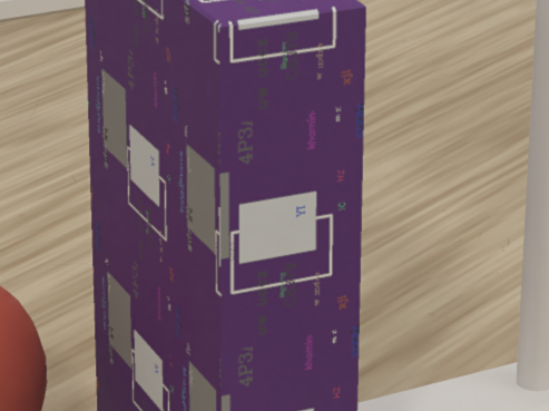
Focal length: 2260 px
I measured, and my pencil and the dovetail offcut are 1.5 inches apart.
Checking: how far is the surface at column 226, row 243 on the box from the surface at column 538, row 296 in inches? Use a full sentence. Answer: The Euclidean distance from the surface at column 226, row 243 on the box to the surface at column 538, row 296 measures 6 inches.
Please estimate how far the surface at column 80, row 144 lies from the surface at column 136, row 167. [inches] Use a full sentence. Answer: The direct distance between the surface at column 80, row 144 and the surface at column 136, row 167 works out to 11 inches.
